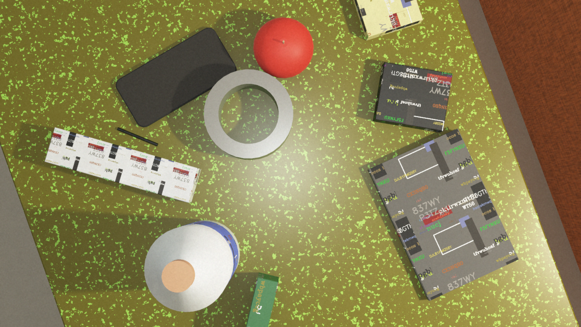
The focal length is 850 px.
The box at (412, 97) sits 109.7cm from the camera.
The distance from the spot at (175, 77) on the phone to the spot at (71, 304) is 32.5cm.
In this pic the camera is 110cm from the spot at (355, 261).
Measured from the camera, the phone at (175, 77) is 109.8cm away.
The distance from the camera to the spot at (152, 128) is 110.3cm.
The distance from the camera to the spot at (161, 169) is 106.3cm.
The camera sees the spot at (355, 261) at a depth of 110cm.
